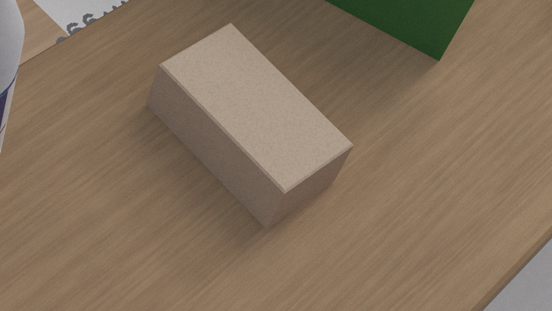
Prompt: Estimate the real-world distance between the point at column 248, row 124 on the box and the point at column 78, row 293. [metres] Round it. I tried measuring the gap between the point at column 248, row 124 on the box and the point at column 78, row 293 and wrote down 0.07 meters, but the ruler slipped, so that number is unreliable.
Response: Approx. 0.09 meters

